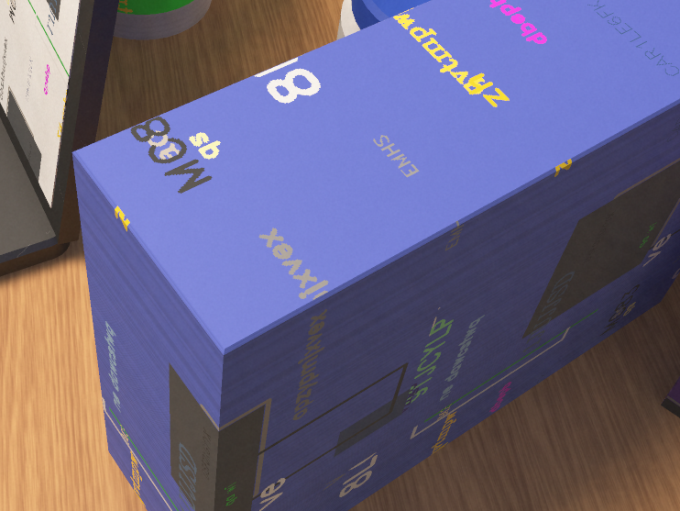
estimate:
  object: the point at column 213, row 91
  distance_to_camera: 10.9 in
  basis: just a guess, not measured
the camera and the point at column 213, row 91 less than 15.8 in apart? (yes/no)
No.
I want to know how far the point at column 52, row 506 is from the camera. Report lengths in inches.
14
